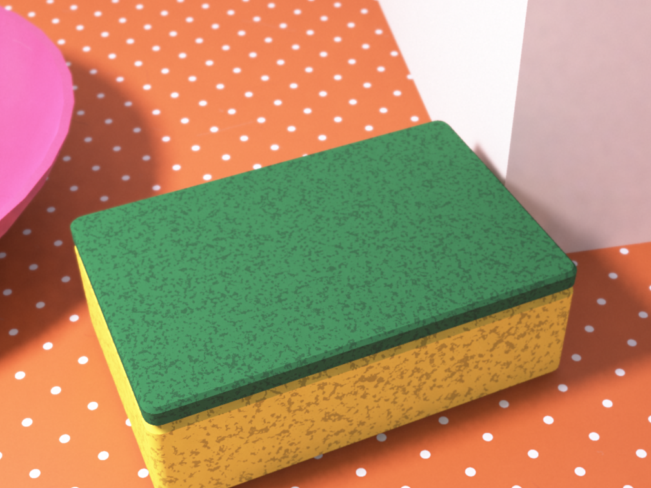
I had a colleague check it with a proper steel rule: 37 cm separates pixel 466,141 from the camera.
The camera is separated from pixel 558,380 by 32 cm.
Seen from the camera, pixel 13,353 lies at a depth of 33 cm.
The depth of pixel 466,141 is 37 cm.
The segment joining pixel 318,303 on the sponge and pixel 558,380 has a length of 8 cm.
